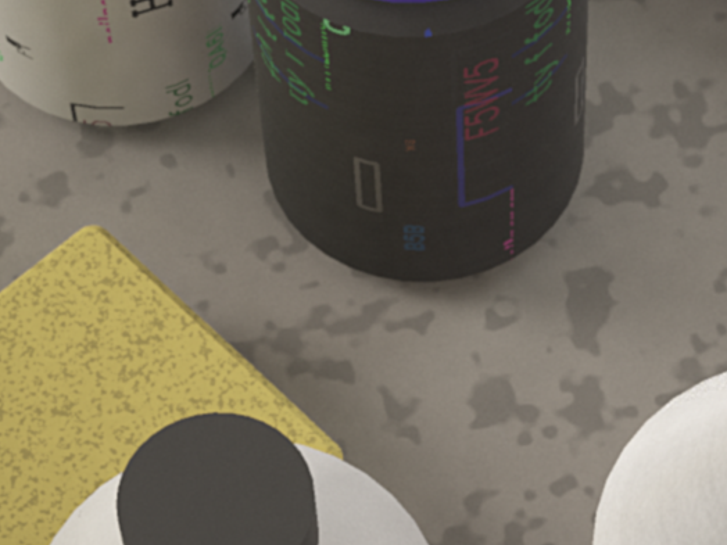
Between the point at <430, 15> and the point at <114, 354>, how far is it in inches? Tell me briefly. Roughly 3.7 inches in a straight line.
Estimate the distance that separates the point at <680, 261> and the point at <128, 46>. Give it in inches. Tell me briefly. The distance is about 4.7 inches.
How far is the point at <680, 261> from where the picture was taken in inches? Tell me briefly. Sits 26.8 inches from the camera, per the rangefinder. No need to estimate: it's 26.8 inches.
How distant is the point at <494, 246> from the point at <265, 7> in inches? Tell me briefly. 3 inches
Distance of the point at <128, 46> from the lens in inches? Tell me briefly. 26.5 inches.
